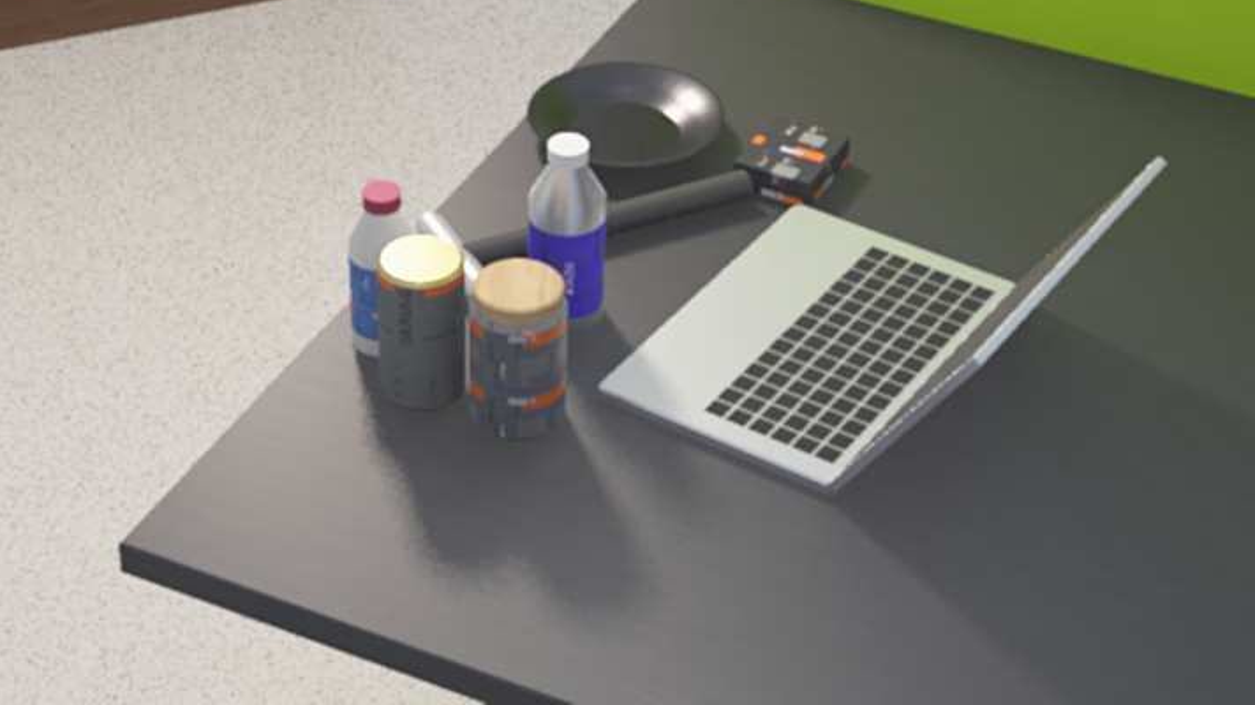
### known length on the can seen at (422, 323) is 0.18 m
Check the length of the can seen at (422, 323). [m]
0.18 m.

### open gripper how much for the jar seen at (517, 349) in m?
0.1 m.

